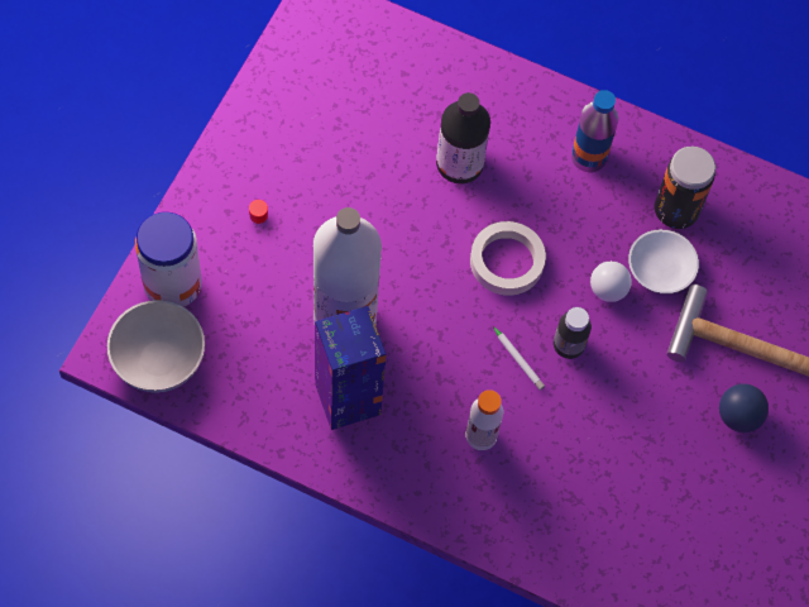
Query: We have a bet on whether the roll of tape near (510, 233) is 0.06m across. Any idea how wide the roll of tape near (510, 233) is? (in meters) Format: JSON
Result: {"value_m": 0.1}
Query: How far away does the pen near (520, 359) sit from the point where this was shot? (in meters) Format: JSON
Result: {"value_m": 2.54}
